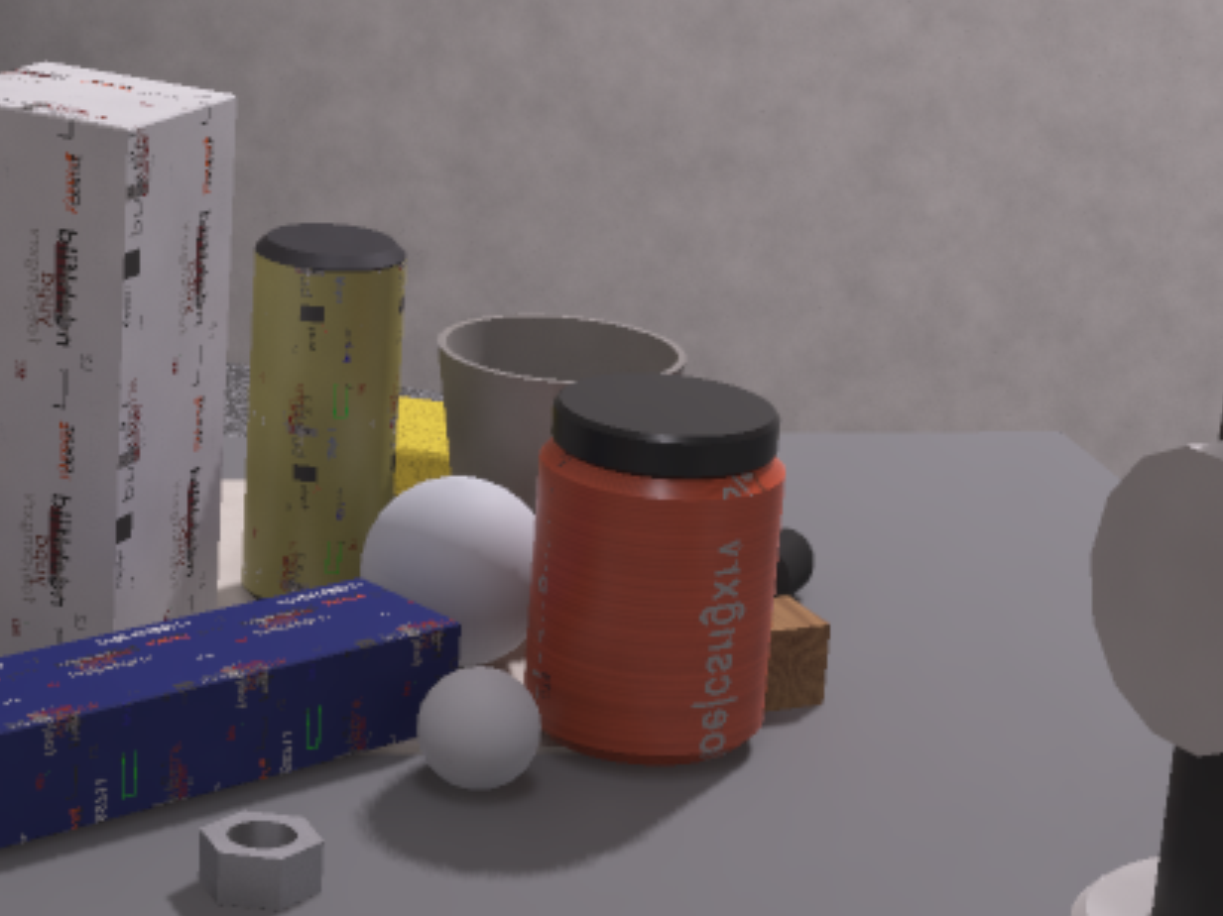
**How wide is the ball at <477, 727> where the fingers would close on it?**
0.04 meters

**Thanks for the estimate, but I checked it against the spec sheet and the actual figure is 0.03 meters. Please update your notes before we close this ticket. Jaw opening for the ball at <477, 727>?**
0.03 meters

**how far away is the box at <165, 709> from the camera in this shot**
0.87 meters

